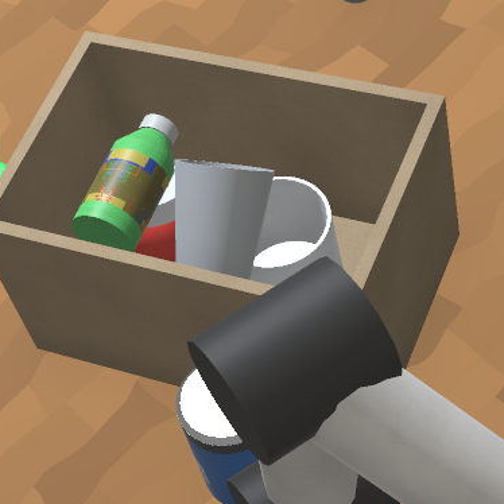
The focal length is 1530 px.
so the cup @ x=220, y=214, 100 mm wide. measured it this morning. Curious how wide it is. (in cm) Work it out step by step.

Real span ≈ 10.0 cm (as stated)
No estimate is needed, so the answer is 10.0 cm.
